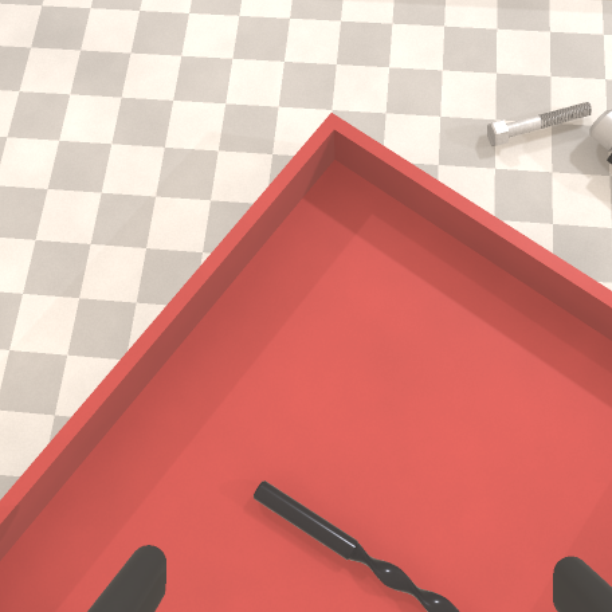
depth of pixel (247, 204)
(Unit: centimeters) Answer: 26.8 cm
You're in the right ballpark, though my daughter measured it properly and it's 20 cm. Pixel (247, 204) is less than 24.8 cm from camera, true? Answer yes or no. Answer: yes
